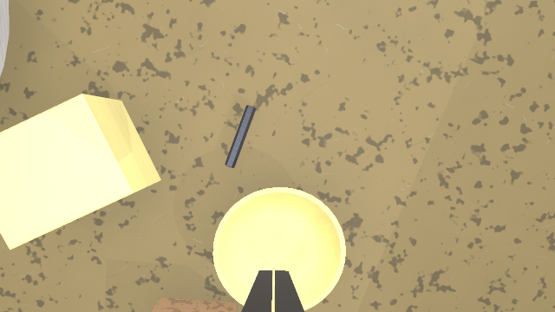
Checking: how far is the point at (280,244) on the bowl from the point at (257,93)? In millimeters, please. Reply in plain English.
Just about 98mm.
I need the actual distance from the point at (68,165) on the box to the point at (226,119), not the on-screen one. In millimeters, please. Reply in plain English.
Looks like 87mm.
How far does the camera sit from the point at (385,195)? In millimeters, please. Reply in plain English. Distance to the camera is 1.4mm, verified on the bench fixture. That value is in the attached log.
1.4mm can't be right. It looks like about 199mm.
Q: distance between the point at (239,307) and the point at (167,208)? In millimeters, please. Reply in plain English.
roughly 81mm
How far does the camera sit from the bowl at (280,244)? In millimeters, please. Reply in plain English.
About 197mm.
